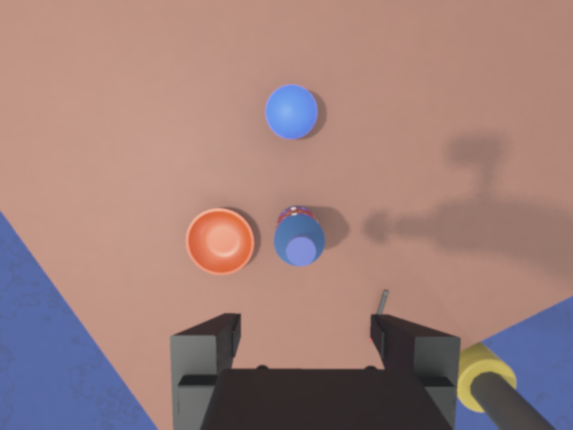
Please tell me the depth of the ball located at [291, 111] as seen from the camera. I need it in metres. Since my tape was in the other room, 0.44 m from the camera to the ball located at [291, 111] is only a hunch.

Depth: 0.353 m.

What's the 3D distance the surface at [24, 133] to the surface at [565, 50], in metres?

0.748 m or so.

